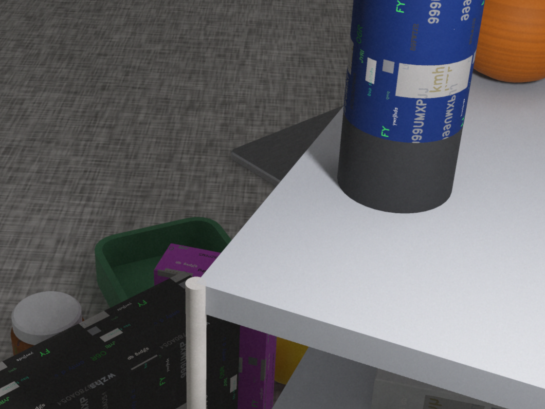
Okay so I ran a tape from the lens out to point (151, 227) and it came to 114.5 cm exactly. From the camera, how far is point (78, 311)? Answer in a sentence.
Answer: The depth is 88.1 cm.
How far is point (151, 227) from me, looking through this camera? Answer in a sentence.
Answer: The stated value is 114.5 cm.
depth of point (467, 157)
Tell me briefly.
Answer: Depth: 58.6 cm.
